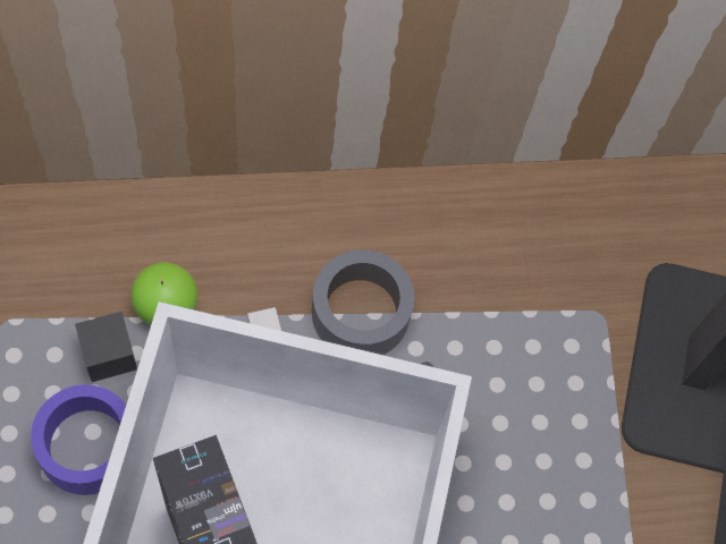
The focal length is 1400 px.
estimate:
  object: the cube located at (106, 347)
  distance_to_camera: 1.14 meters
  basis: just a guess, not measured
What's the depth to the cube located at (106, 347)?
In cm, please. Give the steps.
True size ≈ 4.7 cm
Opposite edges: (83, 353), (129, 340)
Size in the image = √((129 − 83)² + (353 − 340)²) = 48 px
Distance = focal length × true size / size in the image = 1400 × 4.7 / 48 = 137.1 cm
